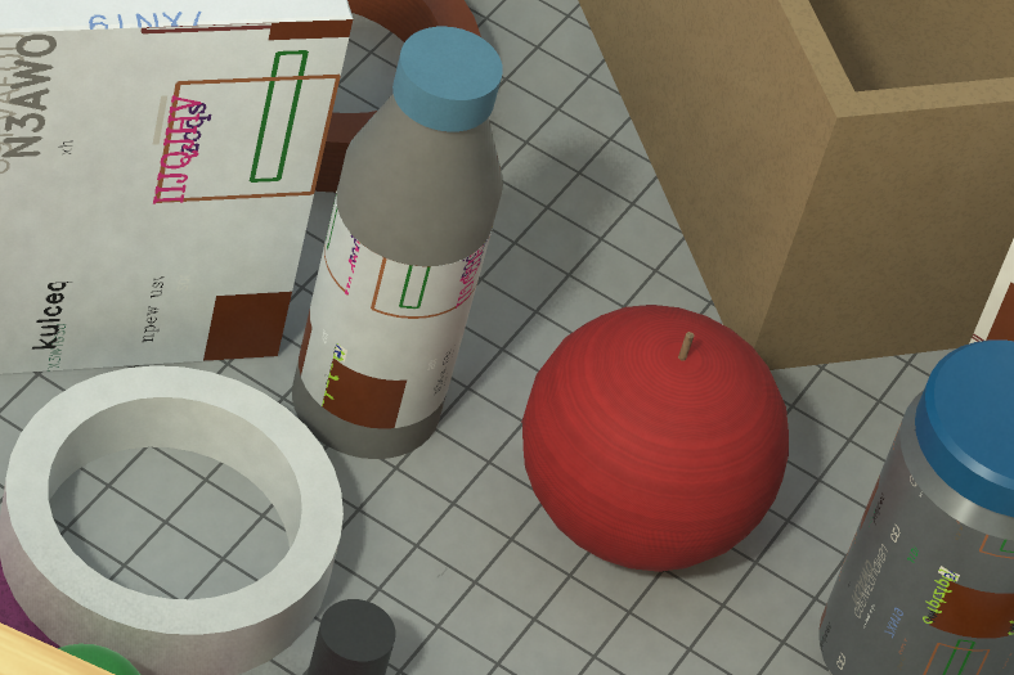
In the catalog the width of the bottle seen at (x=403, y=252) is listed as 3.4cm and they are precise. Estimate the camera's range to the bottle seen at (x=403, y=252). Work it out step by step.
True size ≈ 3.4 cm (from the question)
Endpoints: (329, 223), (483, 261)
Size in the image = sqrt((483 - 329)^2 + (261 - 223)^2) = 159 px
Focal length ≈ 3670 px
Distance from the camera = focal length * true size / size in the image = 3670 * 3.4 / 159 = 78.5 cm
